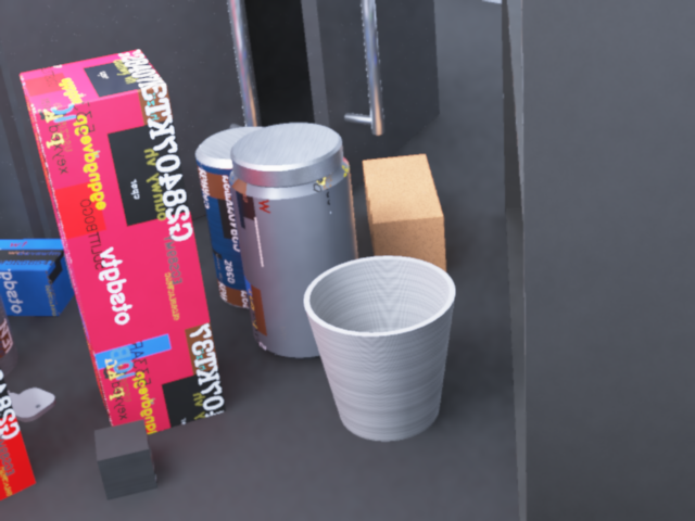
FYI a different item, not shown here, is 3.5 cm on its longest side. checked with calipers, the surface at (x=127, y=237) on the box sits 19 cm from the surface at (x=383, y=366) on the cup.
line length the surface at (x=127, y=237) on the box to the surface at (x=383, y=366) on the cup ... 19 cm
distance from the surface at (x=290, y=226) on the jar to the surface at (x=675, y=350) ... 43 cm
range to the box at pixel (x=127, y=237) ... 71 cm
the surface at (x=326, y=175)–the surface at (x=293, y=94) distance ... 56 cm
